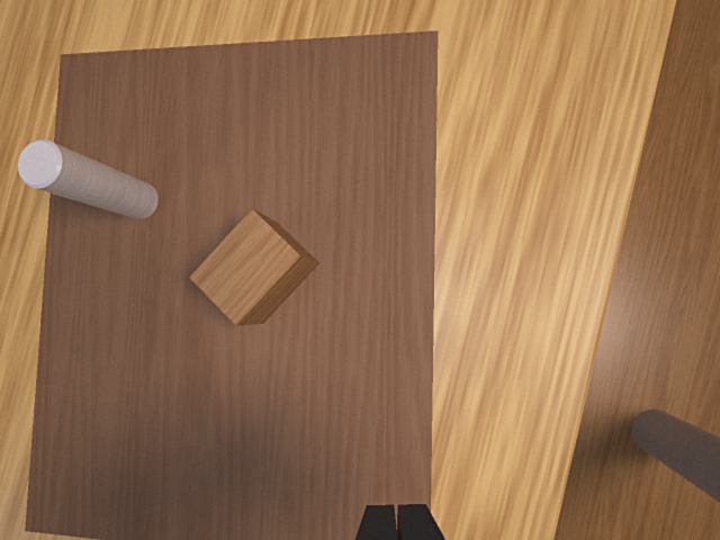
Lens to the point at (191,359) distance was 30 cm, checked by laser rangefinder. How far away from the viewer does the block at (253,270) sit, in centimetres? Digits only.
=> 26
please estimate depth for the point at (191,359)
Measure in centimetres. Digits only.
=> 30
